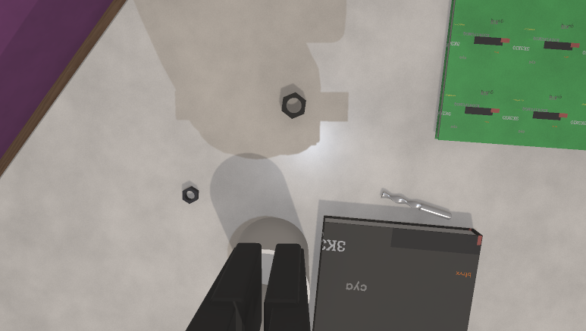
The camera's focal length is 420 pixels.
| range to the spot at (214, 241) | 37.7 cm |
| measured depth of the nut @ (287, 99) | 34.6 cm |
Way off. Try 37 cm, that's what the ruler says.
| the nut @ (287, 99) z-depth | 37 cm |
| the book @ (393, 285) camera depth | 38.2 cm |
